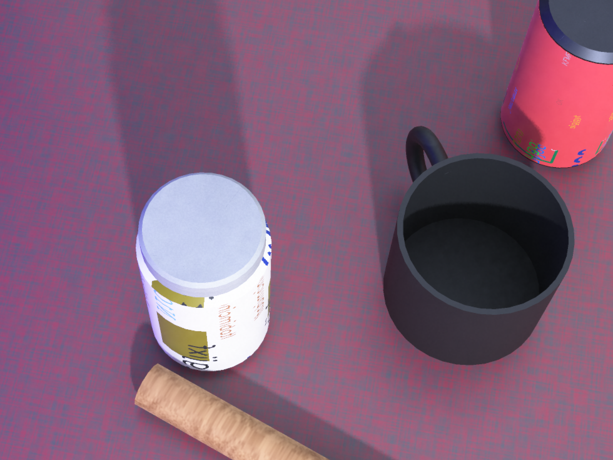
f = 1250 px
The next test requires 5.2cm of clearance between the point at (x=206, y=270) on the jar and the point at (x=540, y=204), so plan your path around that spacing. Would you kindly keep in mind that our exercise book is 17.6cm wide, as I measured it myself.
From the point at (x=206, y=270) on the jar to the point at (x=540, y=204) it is 19.5cm.
